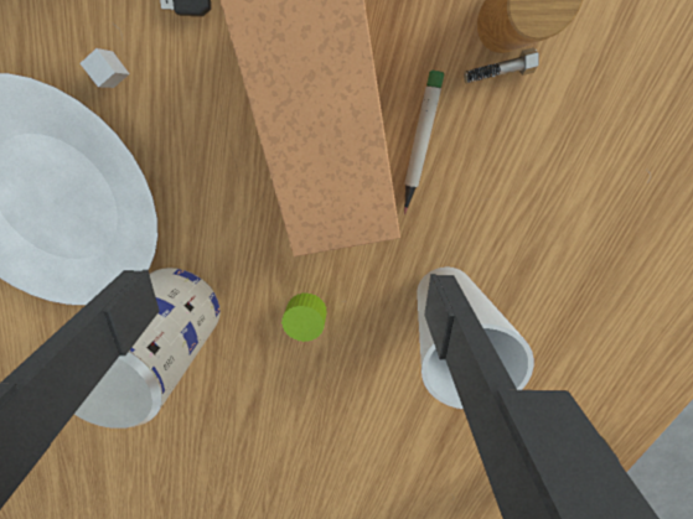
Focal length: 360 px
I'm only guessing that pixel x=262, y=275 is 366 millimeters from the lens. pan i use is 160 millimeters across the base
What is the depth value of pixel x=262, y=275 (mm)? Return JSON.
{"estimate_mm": 309}
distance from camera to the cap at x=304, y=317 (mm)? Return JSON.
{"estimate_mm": 298}
